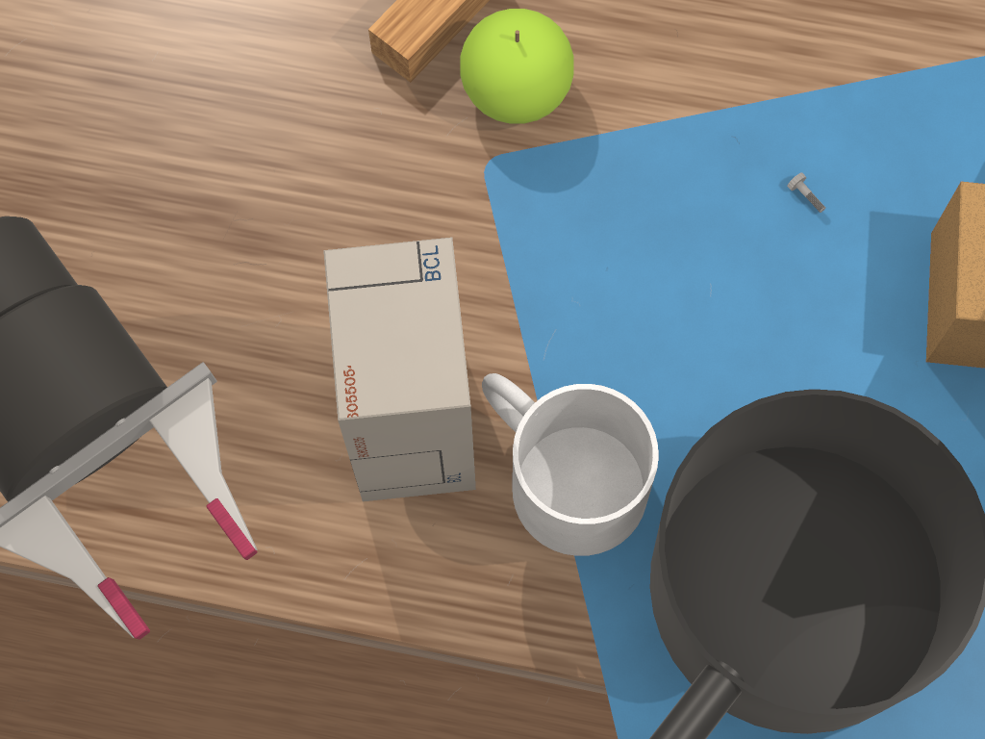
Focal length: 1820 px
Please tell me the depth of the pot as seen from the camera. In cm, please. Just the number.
102.1

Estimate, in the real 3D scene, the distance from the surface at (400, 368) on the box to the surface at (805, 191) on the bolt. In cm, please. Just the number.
32.1

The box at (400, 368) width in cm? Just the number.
6.4

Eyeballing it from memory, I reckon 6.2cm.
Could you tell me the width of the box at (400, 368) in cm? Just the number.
6.4

